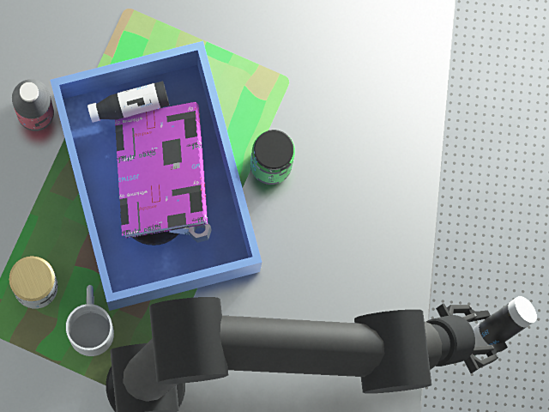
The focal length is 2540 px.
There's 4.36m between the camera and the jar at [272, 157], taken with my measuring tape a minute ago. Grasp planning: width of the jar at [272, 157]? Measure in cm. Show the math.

Depth ≈ 436.0 cm (your figure)
Endpoints: (251, 157), (293, 157)
Size in pixels = 293 - 251 = 42 px
Real size = depth · size in pixels / focal length = 436.0 · 42 / 2540 = 7.2 cm
